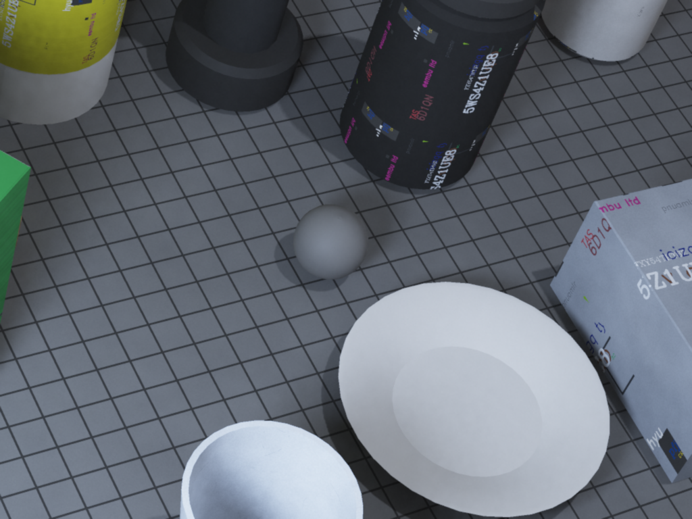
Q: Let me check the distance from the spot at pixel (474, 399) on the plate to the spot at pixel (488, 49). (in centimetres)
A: 18.1 cm
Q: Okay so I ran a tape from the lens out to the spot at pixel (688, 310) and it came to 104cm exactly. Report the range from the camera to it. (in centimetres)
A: 104 cm
